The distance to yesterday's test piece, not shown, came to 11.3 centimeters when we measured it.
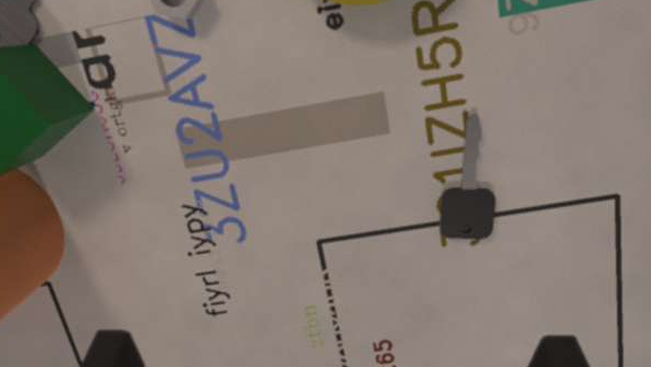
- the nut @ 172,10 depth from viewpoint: 20.1 centimeters
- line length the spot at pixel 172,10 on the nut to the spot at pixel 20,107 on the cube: 6.7 centimeters
